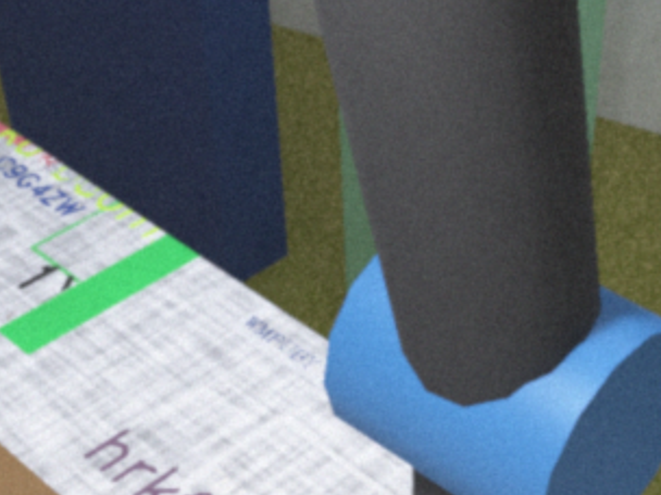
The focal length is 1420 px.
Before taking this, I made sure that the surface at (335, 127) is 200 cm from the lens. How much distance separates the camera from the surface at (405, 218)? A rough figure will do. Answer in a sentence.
The z-distance from the camera to the surface at (405, 218) is 29 cm.
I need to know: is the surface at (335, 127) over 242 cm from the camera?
no
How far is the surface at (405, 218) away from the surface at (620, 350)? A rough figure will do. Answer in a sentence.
Measured in 3D, the distance from the surface at (405, 218) to the surface at (620, 350) is 7 cm.
